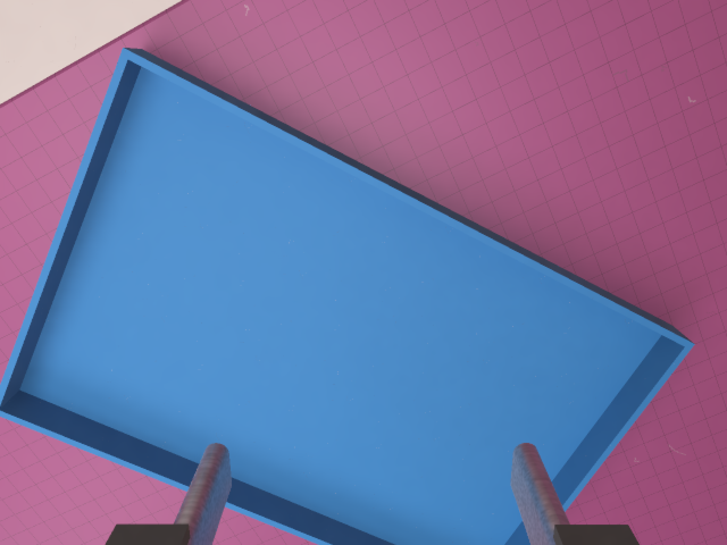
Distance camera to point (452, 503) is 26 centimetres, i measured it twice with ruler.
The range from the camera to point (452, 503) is 26 centimetres.
